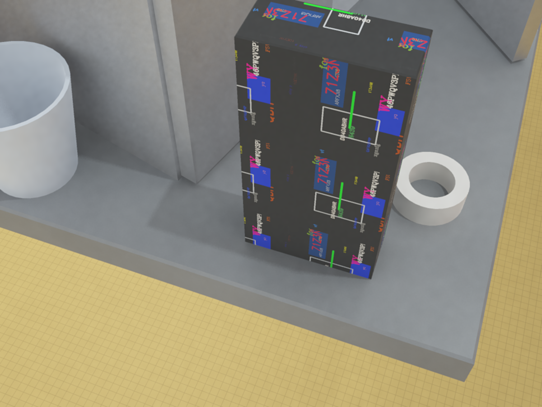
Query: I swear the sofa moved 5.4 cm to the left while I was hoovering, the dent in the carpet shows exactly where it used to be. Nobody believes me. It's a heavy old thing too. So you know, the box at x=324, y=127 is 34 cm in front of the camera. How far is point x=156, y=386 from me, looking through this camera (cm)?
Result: about 130.3 cm
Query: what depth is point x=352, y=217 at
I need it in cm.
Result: about 38.8 cm
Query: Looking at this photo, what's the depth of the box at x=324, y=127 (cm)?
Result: 34 cm
